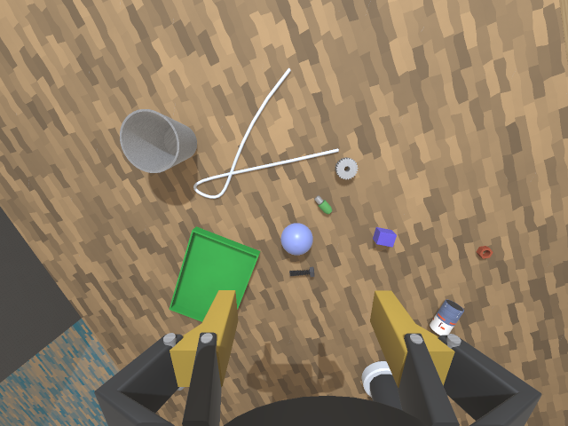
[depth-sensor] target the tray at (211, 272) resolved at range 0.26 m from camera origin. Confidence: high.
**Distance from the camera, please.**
0.26 m.

